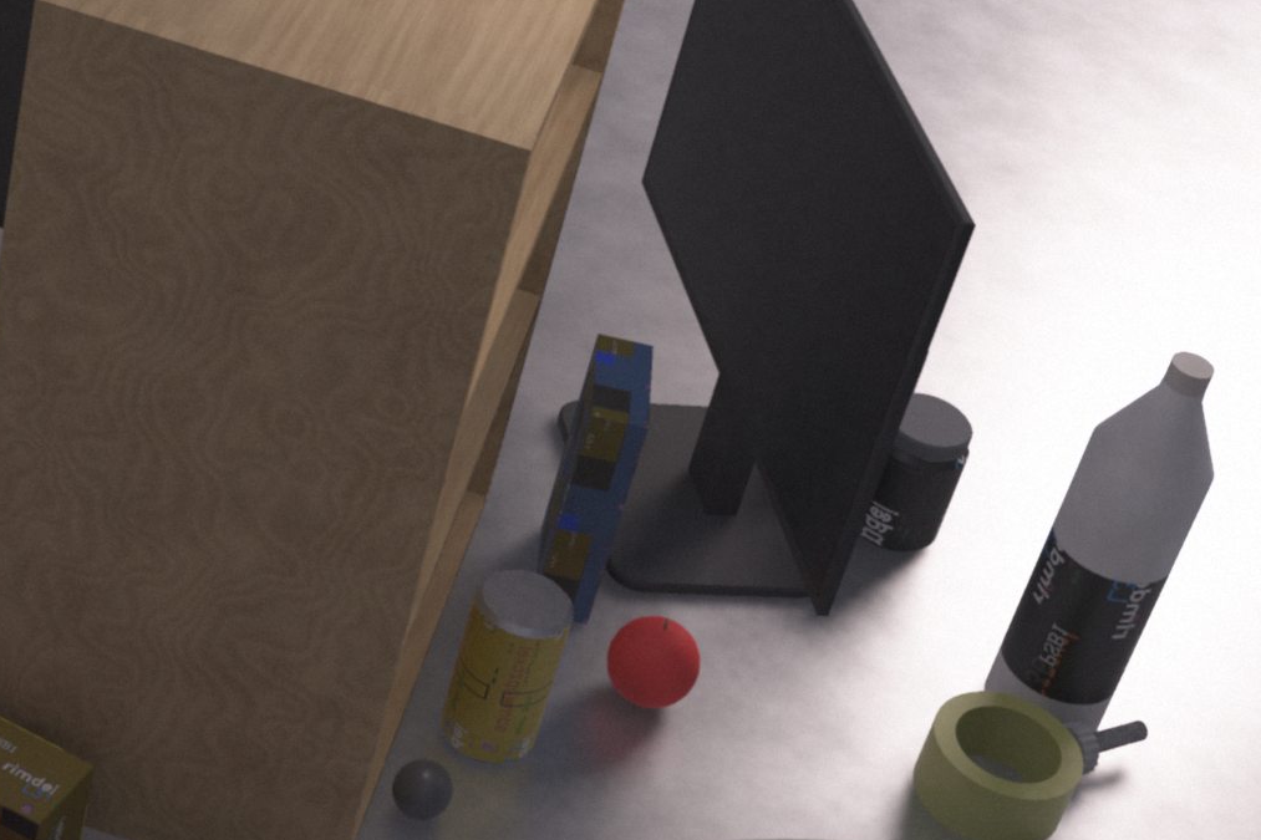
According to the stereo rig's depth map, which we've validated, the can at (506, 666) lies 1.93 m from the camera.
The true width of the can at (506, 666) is 0.07 m.
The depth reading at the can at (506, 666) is 1.93 m.
